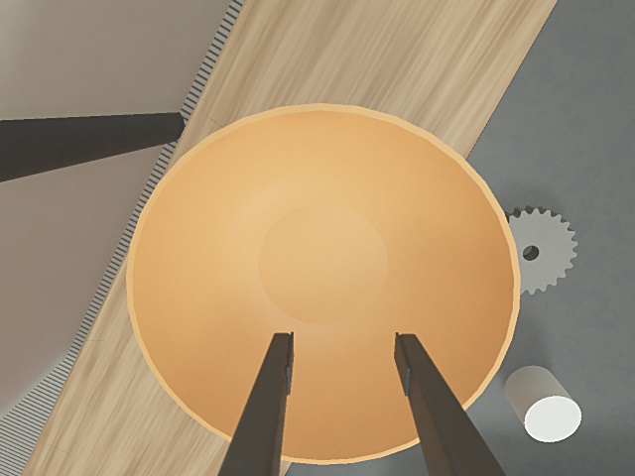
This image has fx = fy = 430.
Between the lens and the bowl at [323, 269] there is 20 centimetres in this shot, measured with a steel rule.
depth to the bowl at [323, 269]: 20 centimetres
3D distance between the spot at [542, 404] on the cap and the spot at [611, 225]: 8.6 centimetres
